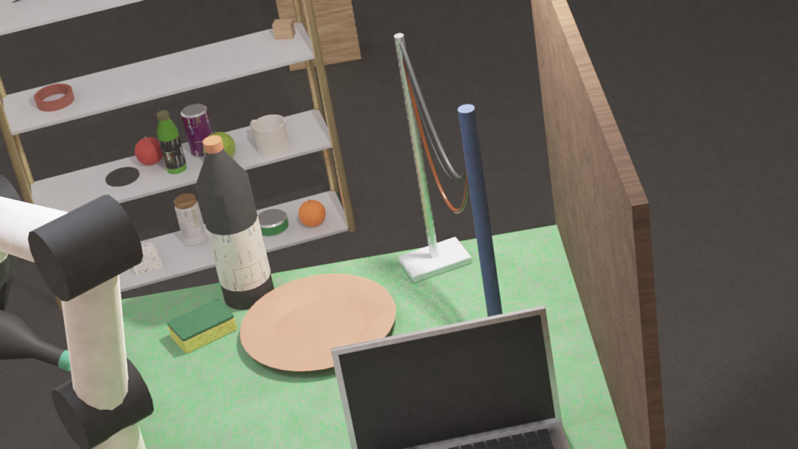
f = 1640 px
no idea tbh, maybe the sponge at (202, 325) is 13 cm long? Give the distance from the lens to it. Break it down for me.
Actual size ≈ 10.4 cm
Endpoints: (173, 339), (231, 312)
Size in pixels = sqrt((231 - 173)^2 + (339 - 312)^2) = 64 px
Distance from the camera = focal length * actual size / size in pixels = 1640 * 10.4 / 64 = 266.5 cm
